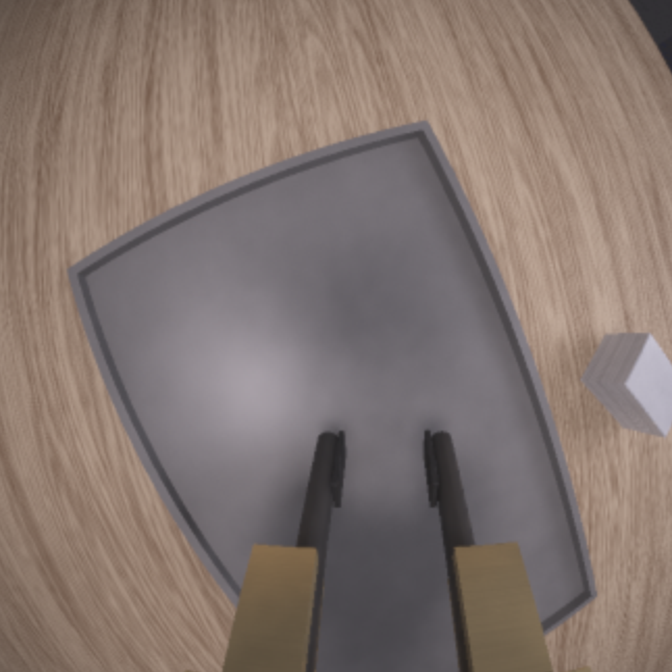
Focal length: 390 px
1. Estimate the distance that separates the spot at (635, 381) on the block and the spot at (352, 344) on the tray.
Looks like 14.5 cm.
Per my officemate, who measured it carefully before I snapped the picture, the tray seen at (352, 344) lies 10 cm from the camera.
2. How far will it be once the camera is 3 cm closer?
That comes to 7 cm.
